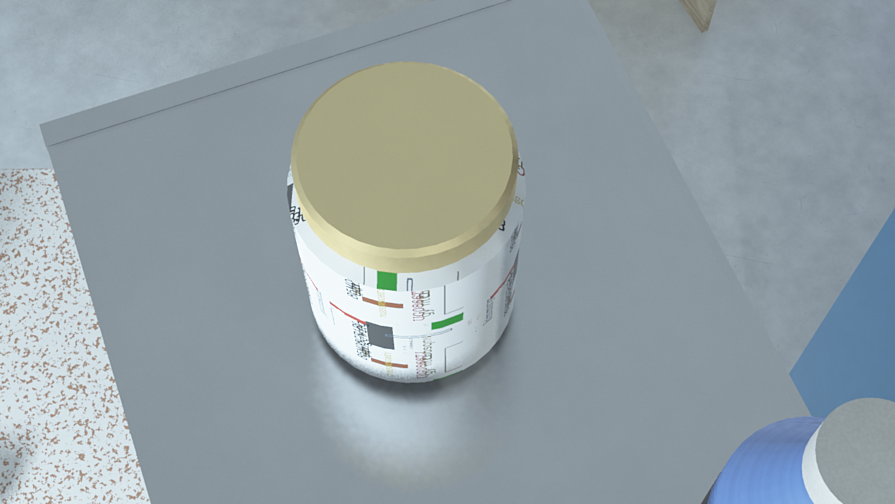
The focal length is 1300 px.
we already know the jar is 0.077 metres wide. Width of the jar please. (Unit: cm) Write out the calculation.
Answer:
Physical span = 7.7 cm, as given
There's nothing to calculate: the width is 7.7 cm.
